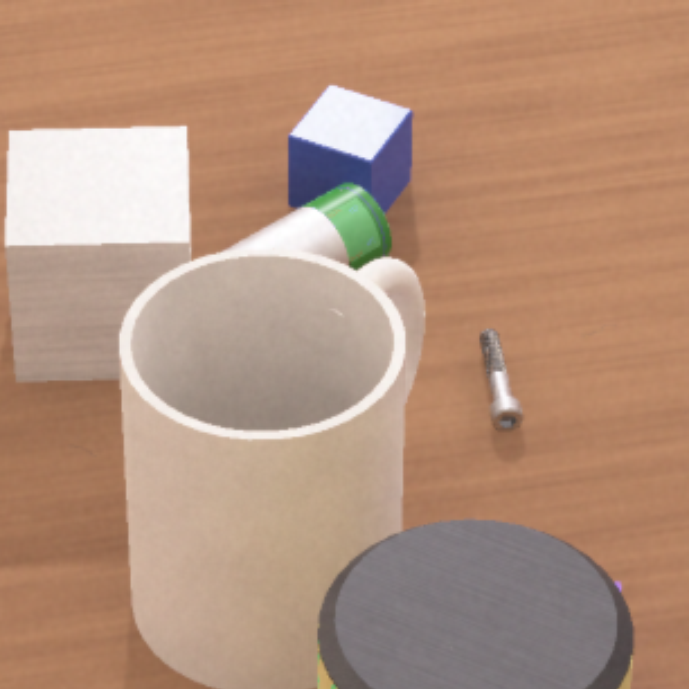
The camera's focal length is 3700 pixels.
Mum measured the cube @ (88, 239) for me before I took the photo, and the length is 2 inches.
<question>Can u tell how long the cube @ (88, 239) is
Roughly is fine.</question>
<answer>From what you told me, 2 inches.</answer>
